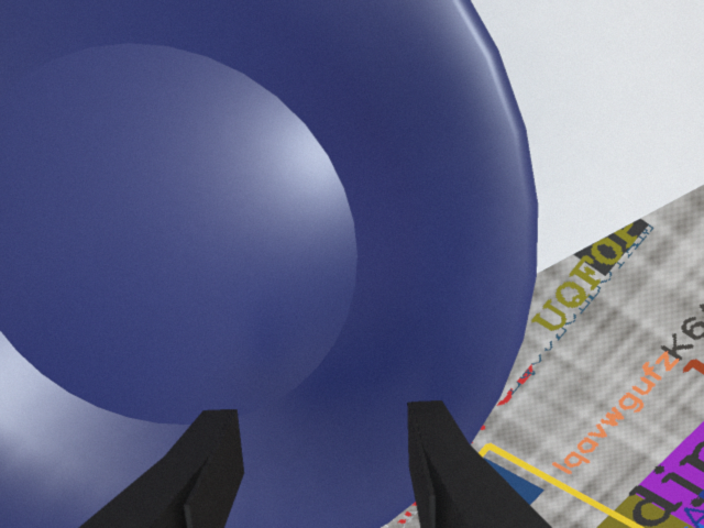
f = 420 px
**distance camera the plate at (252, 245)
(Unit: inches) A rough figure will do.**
I'd say 5 inches.

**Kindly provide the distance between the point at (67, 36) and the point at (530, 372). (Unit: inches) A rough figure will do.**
Close to 6 inches.

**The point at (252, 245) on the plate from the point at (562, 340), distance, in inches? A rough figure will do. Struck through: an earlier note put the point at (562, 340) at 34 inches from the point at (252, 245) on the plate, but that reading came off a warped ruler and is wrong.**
Straight line: 4 inches.

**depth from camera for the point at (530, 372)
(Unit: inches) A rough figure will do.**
Close to 5 inches.

